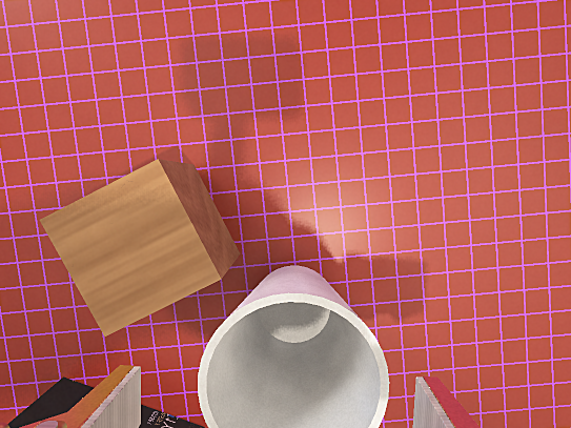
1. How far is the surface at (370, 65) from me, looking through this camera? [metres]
0.204
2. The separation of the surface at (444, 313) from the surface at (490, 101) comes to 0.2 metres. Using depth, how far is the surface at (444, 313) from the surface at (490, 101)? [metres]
0.2
